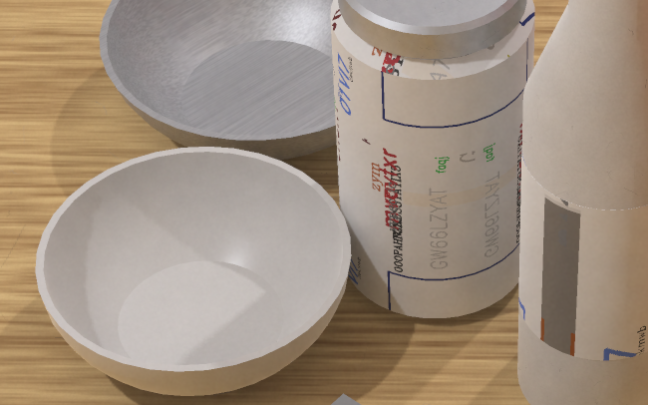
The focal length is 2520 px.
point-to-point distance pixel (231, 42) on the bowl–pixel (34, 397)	21 cm
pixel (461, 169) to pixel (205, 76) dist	19 cm
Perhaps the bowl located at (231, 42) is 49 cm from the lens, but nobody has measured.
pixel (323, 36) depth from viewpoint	108 cm
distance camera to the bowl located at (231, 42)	108 cm
